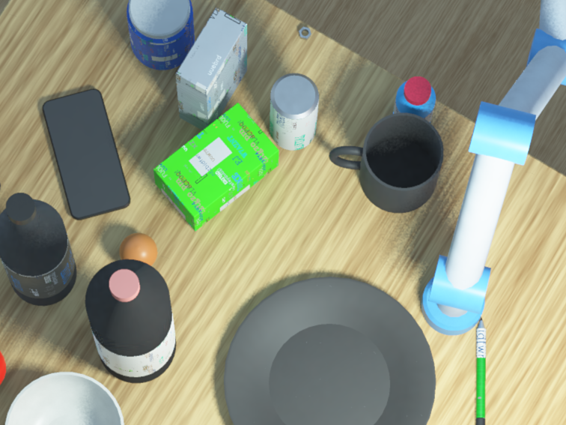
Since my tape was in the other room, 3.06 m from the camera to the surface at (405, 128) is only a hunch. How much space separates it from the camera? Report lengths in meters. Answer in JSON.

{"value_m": 2.91}

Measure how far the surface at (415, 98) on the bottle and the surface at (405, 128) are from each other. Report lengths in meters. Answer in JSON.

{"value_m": 0.06}

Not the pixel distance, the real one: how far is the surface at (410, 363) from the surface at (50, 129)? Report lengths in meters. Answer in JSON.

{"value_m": 0.49}

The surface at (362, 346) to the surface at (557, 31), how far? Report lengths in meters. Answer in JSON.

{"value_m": 0.41}

